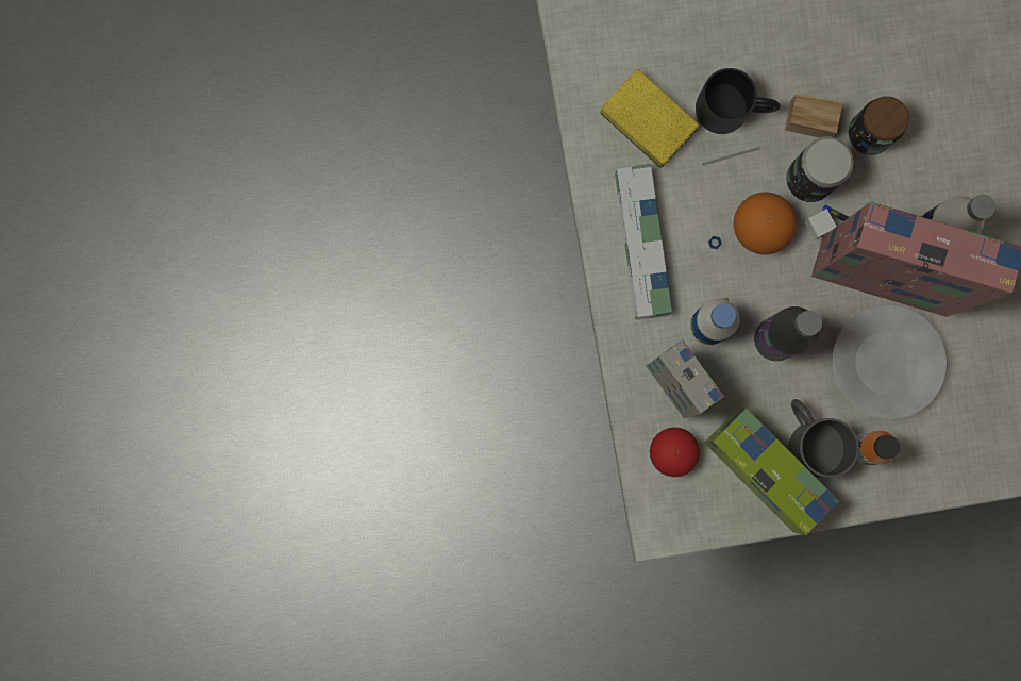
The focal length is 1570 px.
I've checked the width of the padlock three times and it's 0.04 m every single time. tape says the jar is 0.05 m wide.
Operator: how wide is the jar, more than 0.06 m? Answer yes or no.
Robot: No
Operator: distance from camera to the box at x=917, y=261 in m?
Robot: 1.56 m
